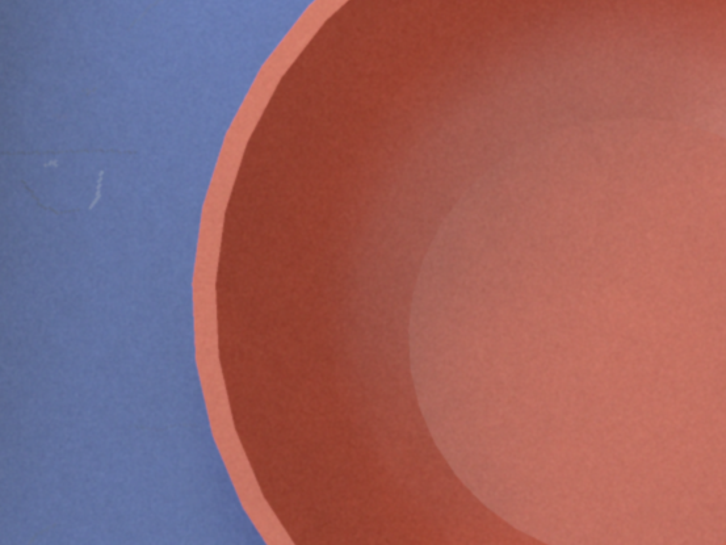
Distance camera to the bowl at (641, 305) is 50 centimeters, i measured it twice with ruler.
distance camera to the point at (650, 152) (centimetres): 50
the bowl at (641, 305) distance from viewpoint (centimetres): 50
